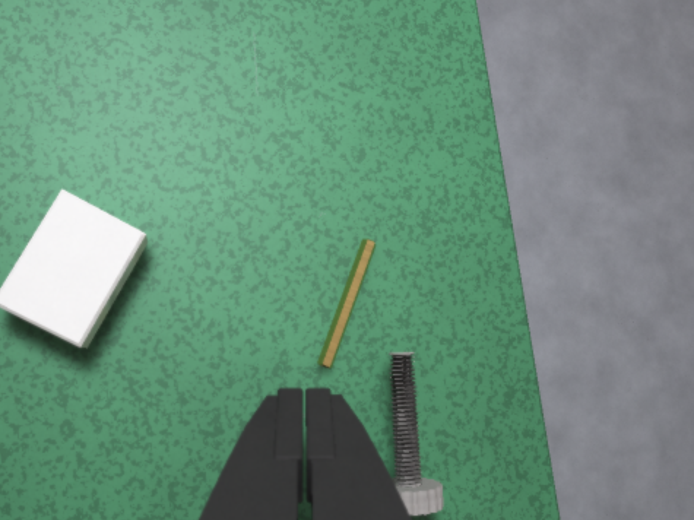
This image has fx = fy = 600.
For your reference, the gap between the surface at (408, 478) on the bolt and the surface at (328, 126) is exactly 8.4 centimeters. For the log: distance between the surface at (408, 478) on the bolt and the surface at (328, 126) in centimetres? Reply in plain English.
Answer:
Going straight from the surface at (408, 478) on the bolt to the surface at (328, 126) covers 8.4 centimeters.
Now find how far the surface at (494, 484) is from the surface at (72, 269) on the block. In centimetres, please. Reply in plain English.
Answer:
The segment joining the surface at (72, 269) on the block and the surface at (494, 484) has a length of 10.9 centimeters.
